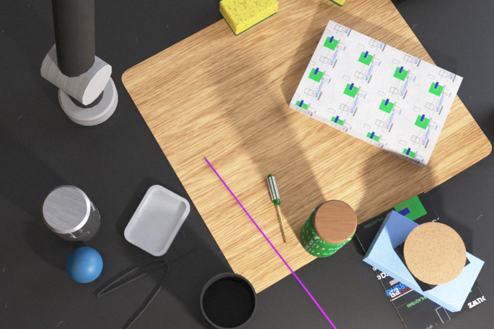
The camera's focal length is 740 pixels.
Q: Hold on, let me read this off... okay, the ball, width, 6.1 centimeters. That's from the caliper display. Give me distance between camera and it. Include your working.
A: Actual size ≈ 6.1 cm (your figure)
Opposite edges: (66, 264), (102, 264)
Size in the image = 102 - 66 = 36 px
Depth = focal length · actual size / size in the image = 740 · 6.1 / 36 = 125.4 cm
